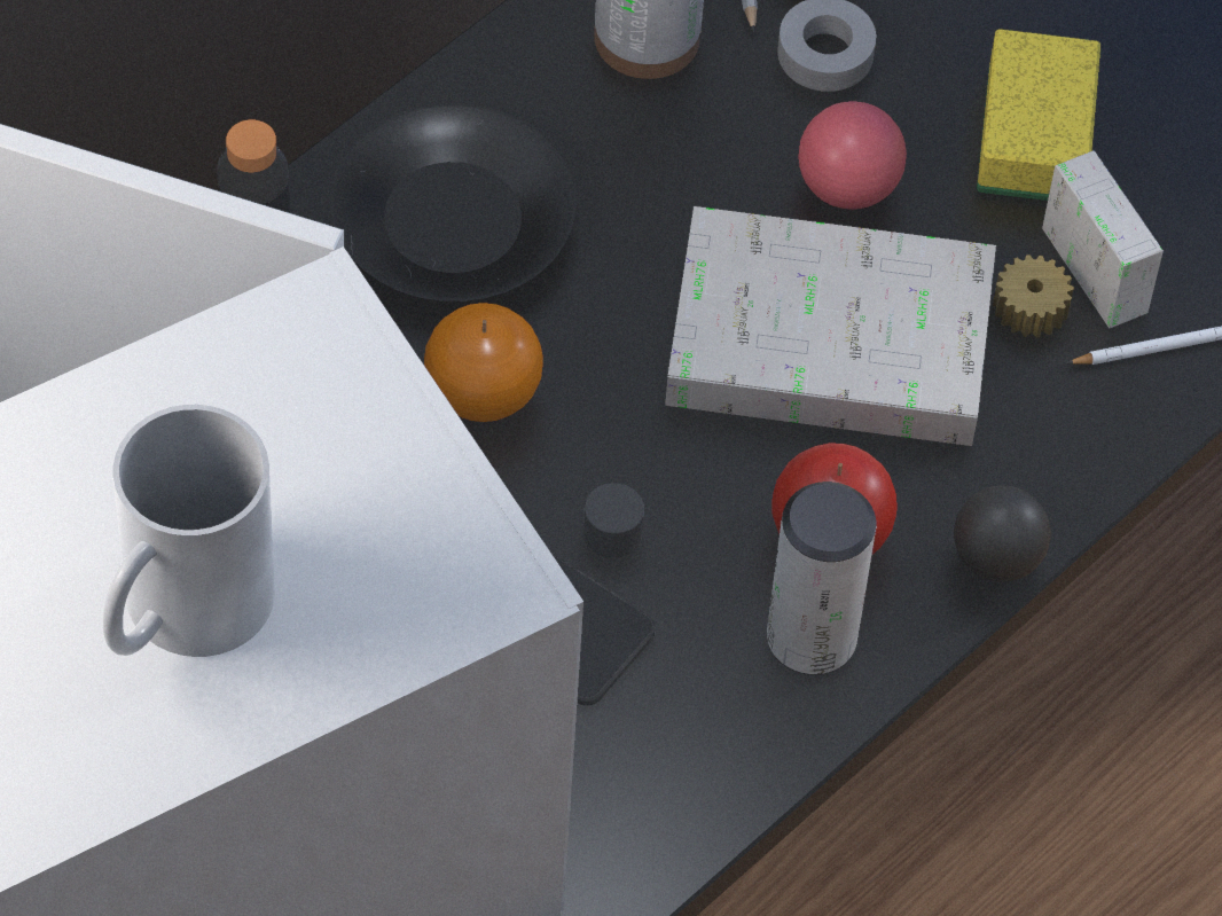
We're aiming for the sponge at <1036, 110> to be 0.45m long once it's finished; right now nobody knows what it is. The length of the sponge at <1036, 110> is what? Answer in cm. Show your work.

Distance ~ 276.7 cm
Edges: (1031, 197), (1047, 35)
Apparent size = sqrt((1047 - 1031)**2 + (197 - 35)**2) = 163 px
Focal length ~ 4410 px
Physical size = distance * apparent size / focal length = 276.7 * 163 / 4410 = 10.2 cm
